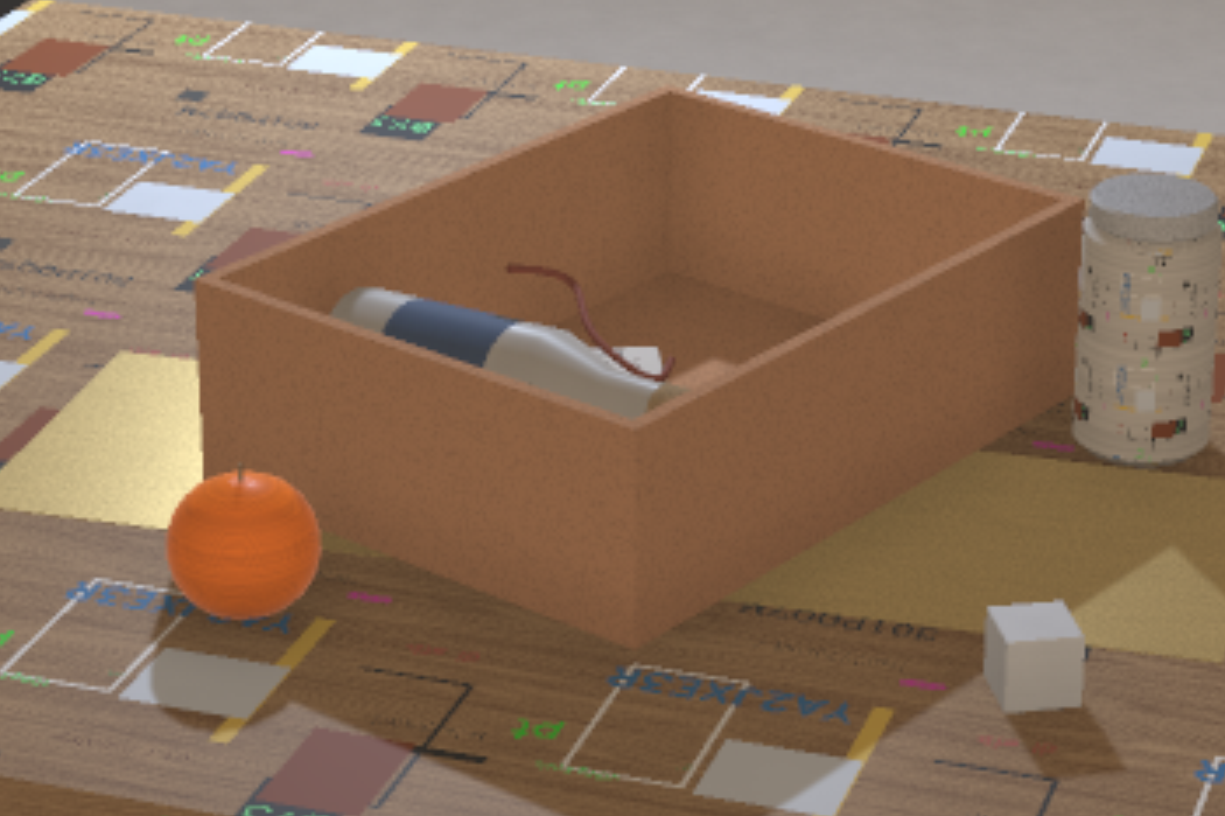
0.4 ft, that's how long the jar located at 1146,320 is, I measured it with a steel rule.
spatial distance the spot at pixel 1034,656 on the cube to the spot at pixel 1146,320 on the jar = 0.7 ft
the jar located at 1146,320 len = 0.4 ft
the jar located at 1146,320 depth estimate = 5.1 ft
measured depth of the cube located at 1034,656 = 4.6 ft
